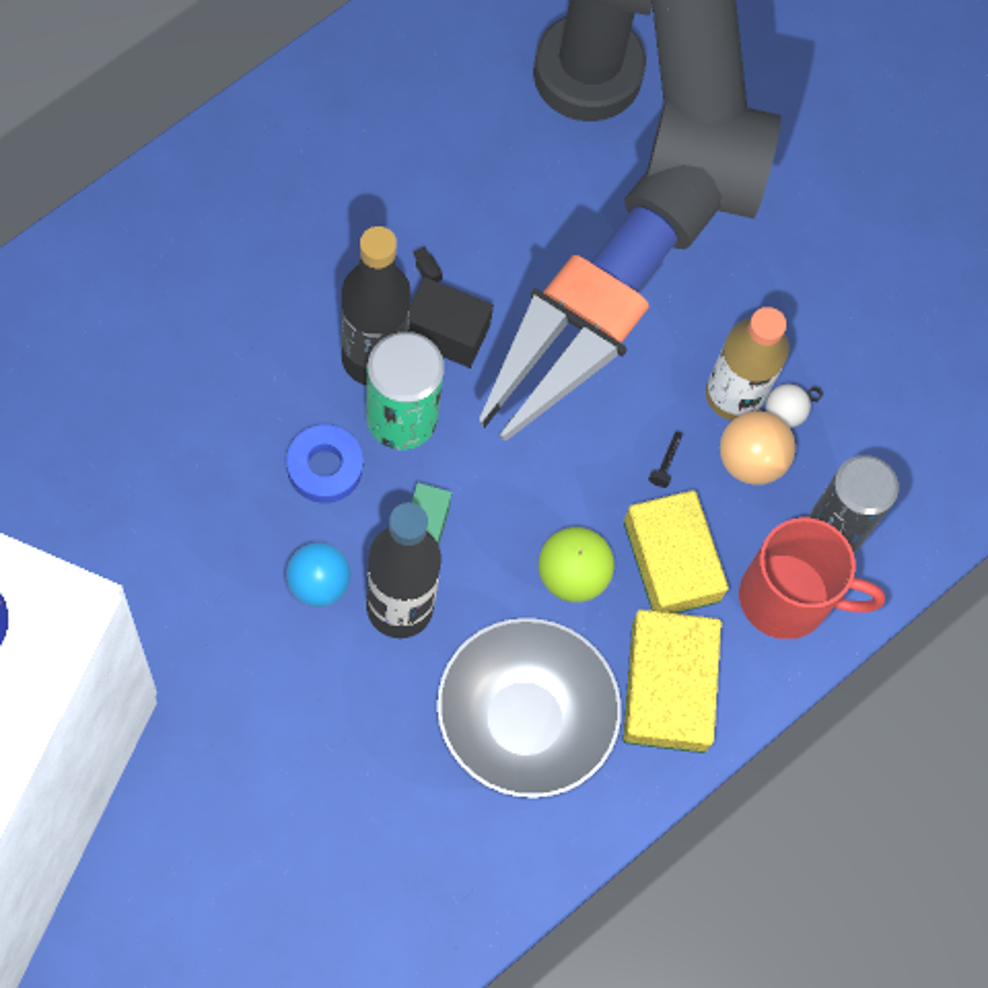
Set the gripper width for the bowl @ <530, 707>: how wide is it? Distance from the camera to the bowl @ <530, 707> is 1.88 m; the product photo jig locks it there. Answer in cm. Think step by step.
Distance from the camera ≈ 188.0 cm (as stated)
Edges: (439, 707), (620, 707)
Size in pixels = 620 - 439 = 181 px
Focal length ≈ 2030 px
Physical size = distance from the camera × size in pixels / focal length = 188.0 × 181 / 2030 = 16.8 cm
